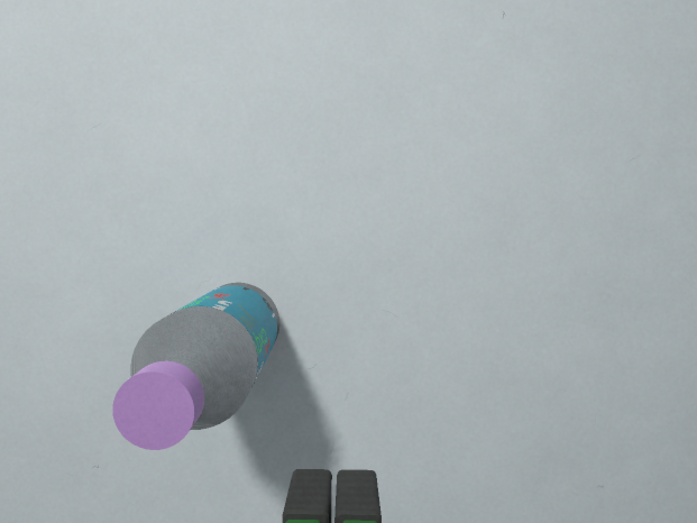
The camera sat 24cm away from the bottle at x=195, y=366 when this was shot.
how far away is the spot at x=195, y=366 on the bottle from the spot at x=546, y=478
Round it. I get 35cm.
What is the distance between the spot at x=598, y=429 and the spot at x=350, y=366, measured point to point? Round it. I get 23cm.
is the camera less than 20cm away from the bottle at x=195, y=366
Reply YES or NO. NO
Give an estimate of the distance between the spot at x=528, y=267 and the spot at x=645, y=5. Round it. It comes to 24cm.
